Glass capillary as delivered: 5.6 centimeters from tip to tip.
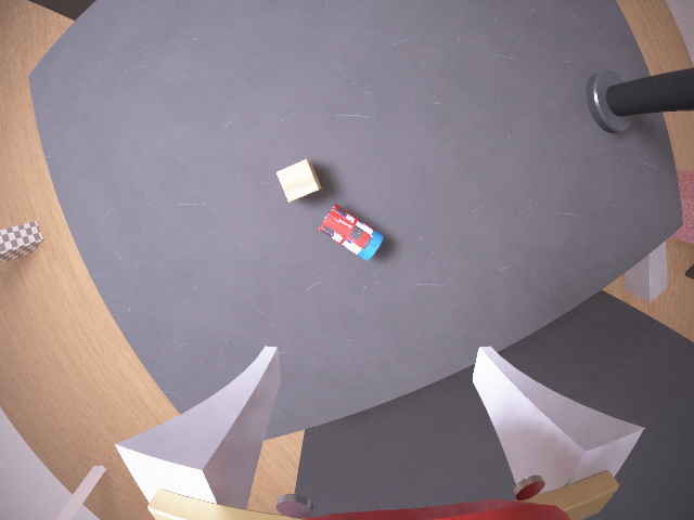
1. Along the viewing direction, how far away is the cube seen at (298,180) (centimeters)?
Approximately 30.1 centimeters
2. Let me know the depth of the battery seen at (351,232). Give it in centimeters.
Approximately 31.4 centimeters
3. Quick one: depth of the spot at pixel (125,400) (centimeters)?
Approximately 148.2 centimeters
